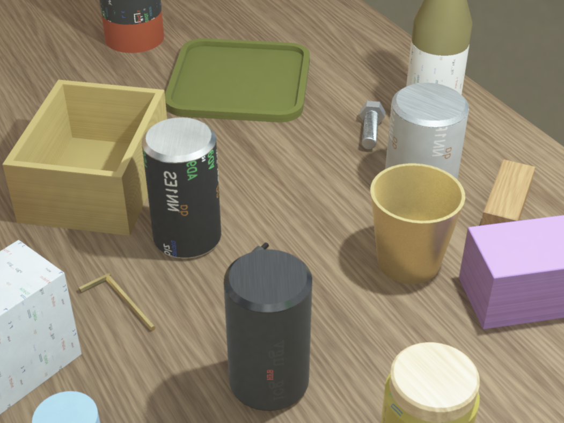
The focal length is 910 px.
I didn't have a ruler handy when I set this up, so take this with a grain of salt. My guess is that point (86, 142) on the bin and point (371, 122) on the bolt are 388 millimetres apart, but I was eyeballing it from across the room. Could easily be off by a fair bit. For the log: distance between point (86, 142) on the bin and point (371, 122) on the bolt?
about 314 millimetres
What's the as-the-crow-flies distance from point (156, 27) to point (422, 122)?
about 443 millimetres
